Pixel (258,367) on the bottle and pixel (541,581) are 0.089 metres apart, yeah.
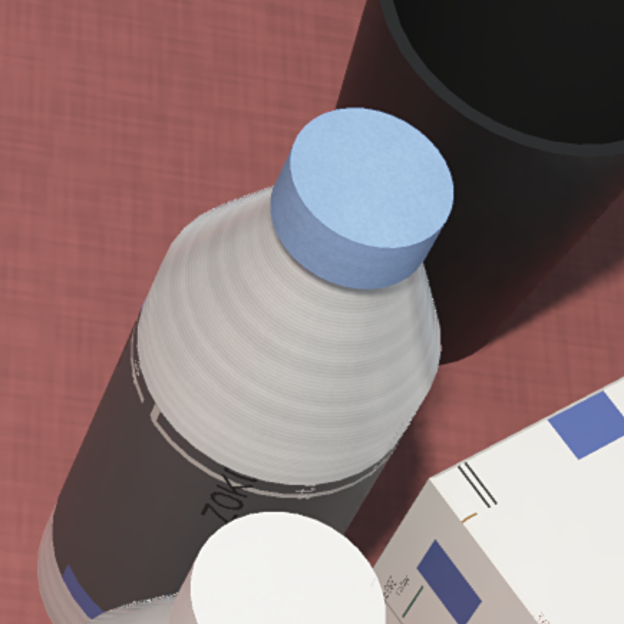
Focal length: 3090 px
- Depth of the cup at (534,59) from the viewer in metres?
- Approximately 0.698 metres.
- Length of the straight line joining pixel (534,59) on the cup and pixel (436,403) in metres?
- Approximately 0.081 metres.
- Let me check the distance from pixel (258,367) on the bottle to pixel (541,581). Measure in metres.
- 0.089 metres.
